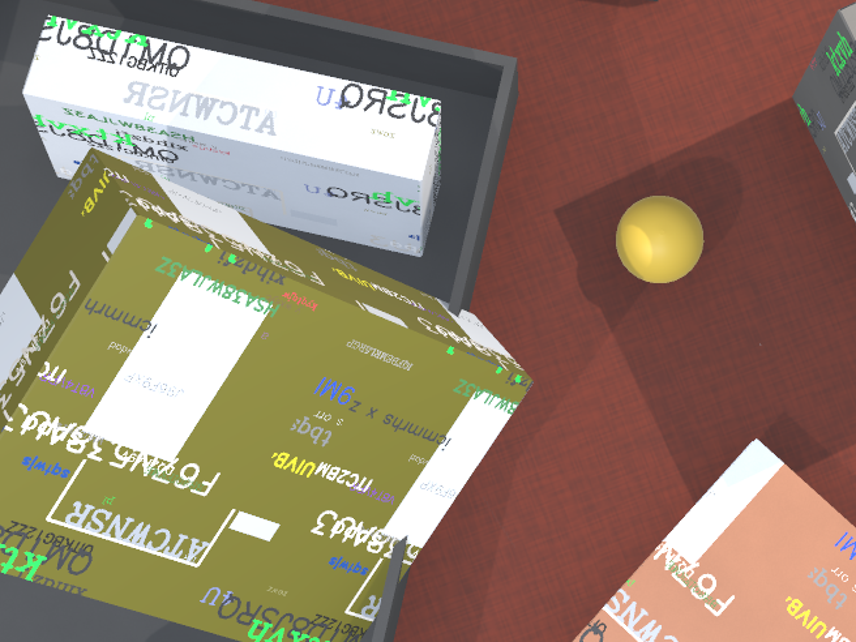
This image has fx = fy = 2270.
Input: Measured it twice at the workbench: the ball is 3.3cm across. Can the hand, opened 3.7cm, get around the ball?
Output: yes
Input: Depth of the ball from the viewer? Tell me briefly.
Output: 86.4cm from the camera.
